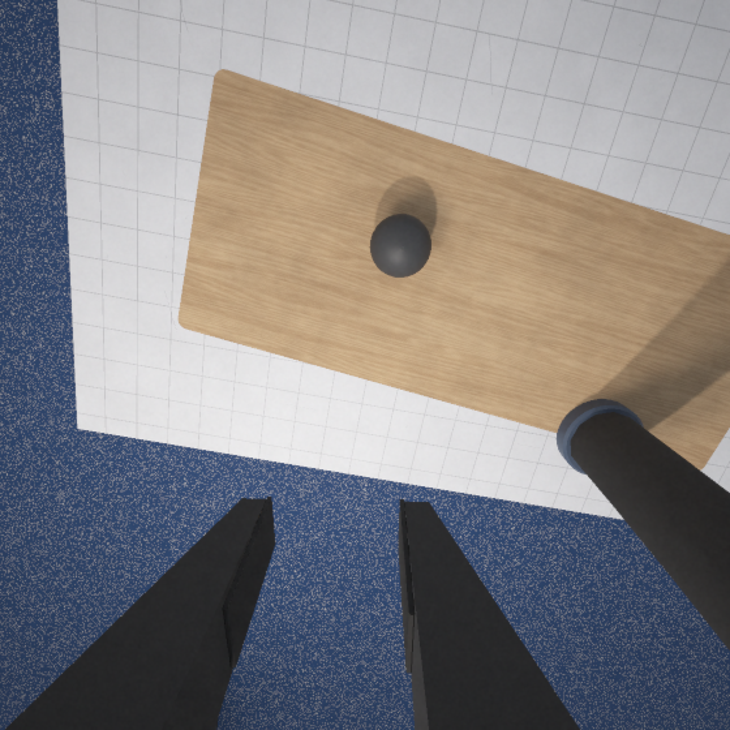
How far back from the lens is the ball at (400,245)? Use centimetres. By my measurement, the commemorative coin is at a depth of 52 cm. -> 36
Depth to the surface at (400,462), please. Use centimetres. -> 50
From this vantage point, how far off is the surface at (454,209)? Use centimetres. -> 41
